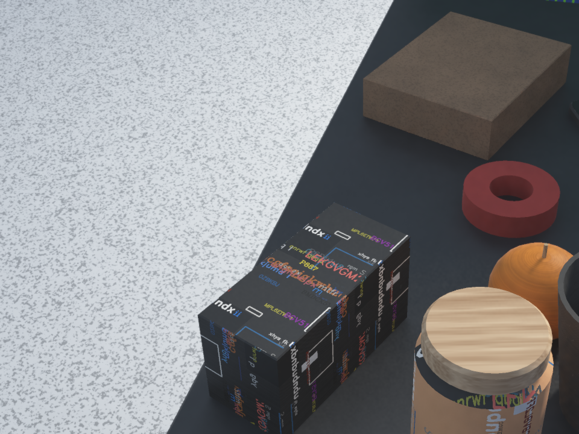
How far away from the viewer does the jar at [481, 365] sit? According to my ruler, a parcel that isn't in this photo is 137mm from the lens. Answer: Around 444mm
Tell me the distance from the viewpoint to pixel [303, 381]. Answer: Around 541mm
